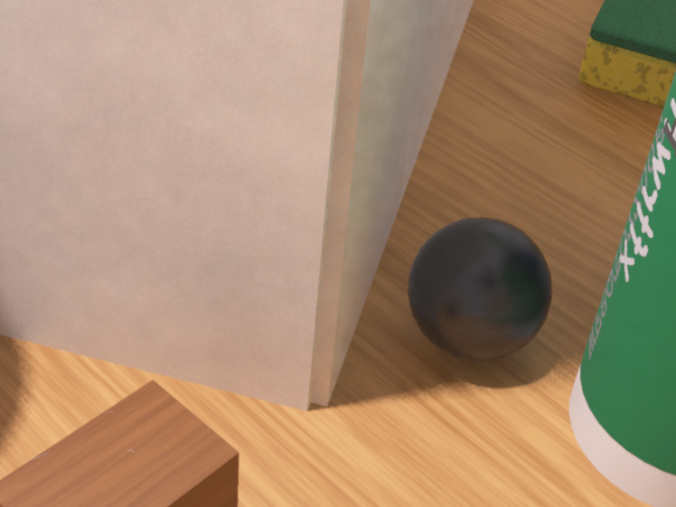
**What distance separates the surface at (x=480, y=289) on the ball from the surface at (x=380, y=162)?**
4.5 centimetres

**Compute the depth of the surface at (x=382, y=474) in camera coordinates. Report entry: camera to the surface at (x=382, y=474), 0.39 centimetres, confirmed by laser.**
0.39 centimetres can't be right. It looks like about 29.5 centimetres.

